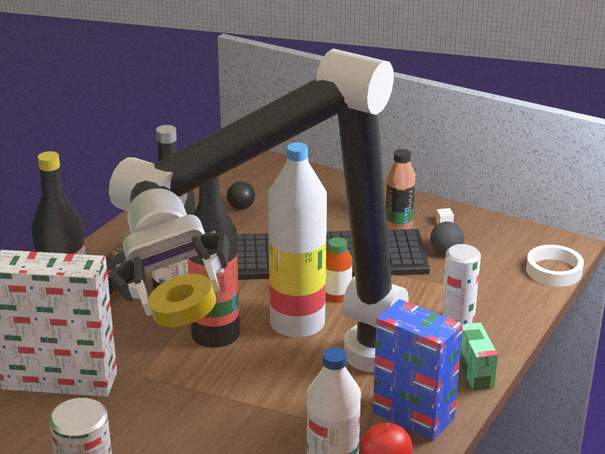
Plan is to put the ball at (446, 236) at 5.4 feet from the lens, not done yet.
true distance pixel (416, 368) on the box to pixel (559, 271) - 1.6 feet.
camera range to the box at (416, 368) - 5.2 feet.
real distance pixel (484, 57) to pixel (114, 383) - 10.2 feet.
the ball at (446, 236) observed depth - 6.6 feet.
